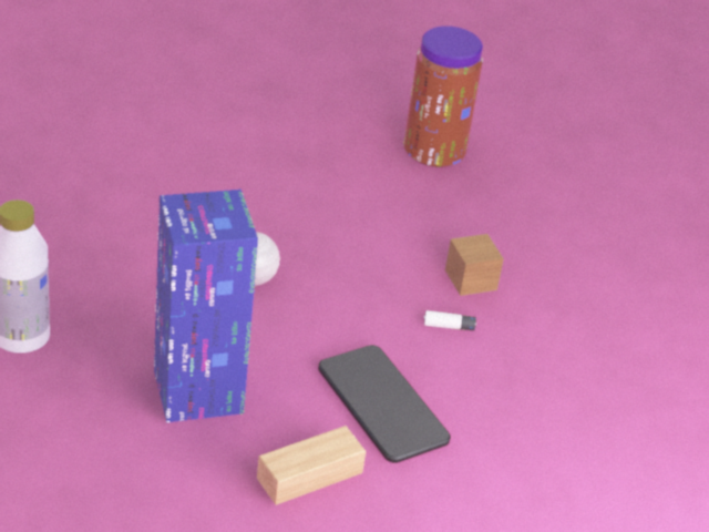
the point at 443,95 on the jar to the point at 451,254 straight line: 0.2 m
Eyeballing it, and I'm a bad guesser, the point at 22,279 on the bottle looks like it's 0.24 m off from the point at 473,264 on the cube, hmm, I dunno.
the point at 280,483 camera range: 1.33 m
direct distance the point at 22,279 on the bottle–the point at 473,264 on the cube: 0.45 m
